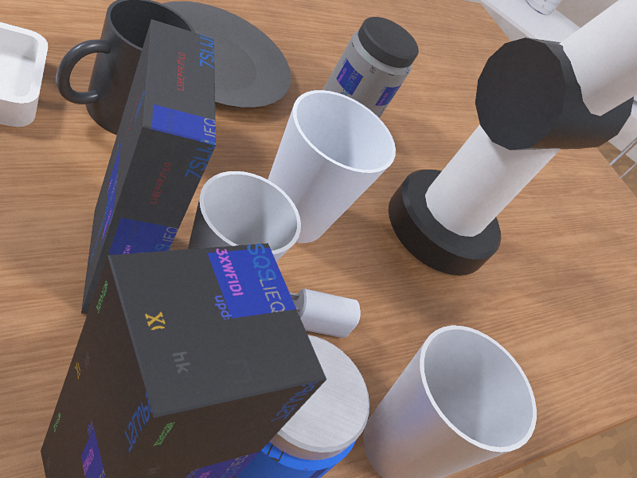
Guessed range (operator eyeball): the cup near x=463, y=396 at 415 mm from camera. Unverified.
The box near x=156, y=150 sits 347 mm from the camera.
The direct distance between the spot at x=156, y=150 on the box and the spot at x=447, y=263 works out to 355 mm.
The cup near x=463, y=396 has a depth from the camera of 487 mm.
